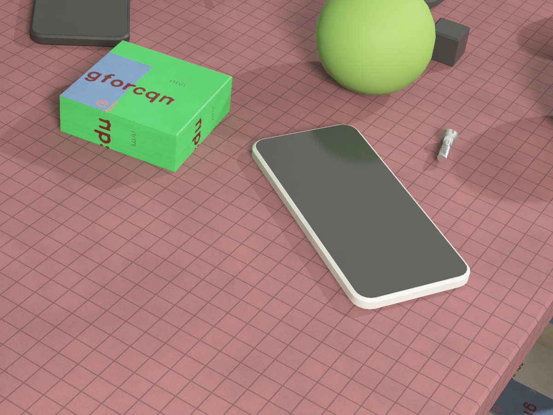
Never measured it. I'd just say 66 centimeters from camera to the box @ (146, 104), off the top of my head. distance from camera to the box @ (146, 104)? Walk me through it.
Actual size: about 9.0 cm
Edge pixels: (78, 79), (213, 128)
Size in the image = sqrt((213 - 78)^2 + (128 - 79)^2) = 144 px
Focal length: about 1170 px
Distance = focal length * actual size / size in the image = 1170 * 9.0 / 144 = 73.1 cm
